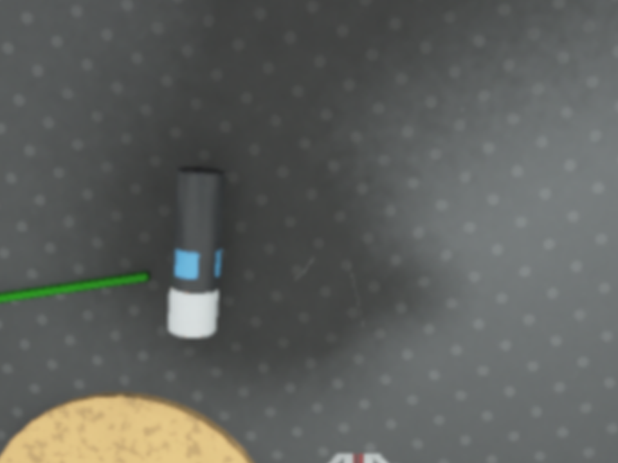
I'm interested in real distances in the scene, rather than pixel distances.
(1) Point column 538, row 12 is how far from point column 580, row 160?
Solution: 4.4cm
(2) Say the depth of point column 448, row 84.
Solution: 22cm
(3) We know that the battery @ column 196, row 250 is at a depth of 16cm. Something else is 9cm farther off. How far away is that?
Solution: 25cm
